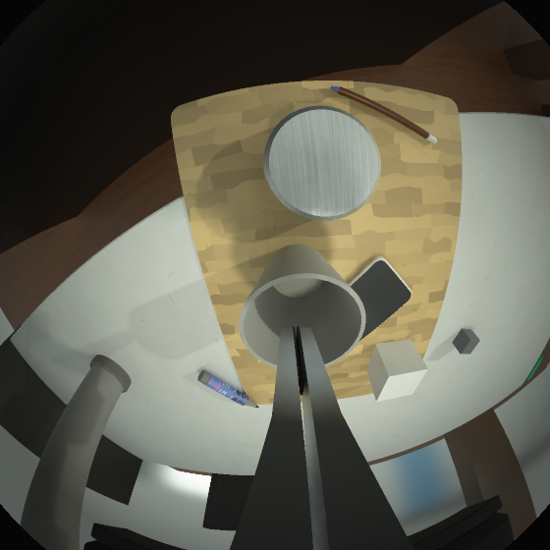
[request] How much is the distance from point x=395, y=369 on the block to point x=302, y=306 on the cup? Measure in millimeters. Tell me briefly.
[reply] That's roughly 135 millimetres.
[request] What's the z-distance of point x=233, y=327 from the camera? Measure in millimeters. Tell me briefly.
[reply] Close to 246 millimetres.
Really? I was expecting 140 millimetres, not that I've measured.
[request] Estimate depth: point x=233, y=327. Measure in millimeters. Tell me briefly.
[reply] Roughly 246 millimetres from the viewpoint.
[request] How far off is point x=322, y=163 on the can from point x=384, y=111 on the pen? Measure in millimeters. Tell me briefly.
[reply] 84 millimetres or so.
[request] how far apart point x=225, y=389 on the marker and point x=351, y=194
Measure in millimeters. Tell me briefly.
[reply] It's about 288 millimetres.
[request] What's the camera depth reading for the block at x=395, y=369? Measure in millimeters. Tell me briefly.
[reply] I'd say 211 millimetres.
